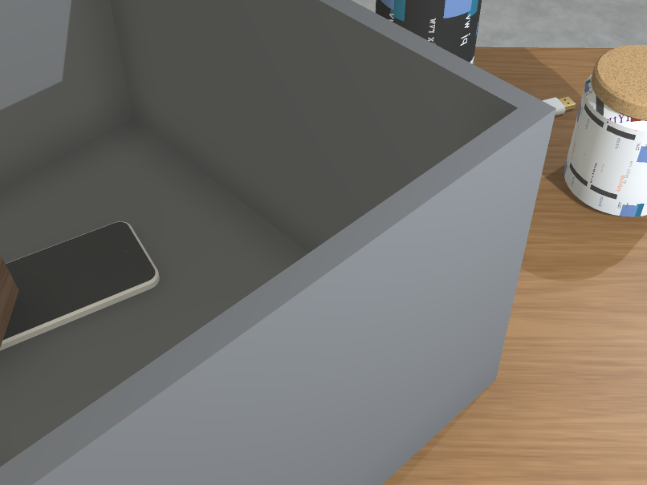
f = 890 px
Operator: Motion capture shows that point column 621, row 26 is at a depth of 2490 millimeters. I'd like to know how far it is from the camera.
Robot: 2490 millimeters
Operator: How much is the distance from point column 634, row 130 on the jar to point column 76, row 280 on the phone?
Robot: 404 millimeters
